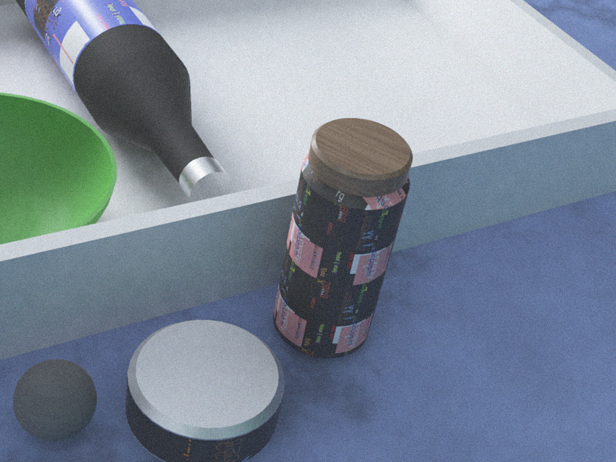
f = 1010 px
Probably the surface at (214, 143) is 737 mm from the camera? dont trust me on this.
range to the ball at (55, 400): 508 mm.
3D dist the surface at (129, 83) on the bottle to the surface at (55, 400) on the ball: 259 mm.
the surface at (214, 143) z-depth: 758 mm.
